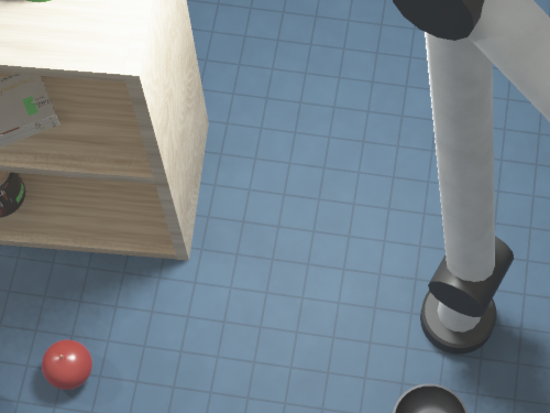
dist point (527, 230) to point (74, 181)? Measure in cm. 64 centimeters.
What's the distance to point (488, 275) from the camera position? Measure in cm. 149 centimeters.
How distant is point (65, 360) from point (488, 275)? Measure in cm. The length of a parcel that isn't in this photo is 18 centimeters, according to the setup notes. 56 centimeters.
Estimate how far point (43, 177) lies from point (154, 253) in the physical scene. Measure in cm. 20 centimeters.
